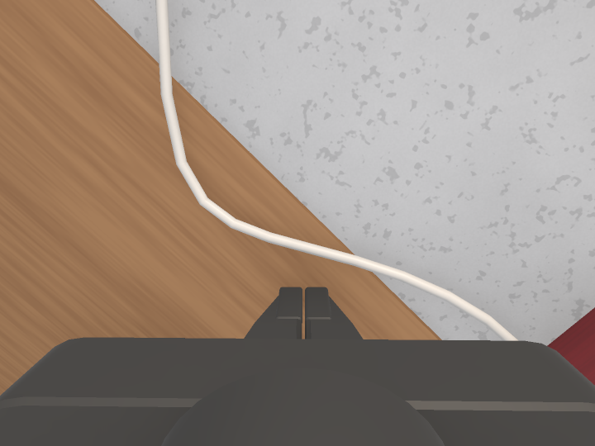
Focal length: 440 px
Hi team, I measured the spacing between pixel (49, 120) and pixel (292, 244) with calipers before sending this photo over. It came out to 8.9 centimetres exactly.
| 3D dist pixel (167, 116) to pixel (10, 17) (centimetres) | 5.7 |
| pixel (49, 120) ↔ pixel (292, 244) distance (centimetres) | 8.9 |
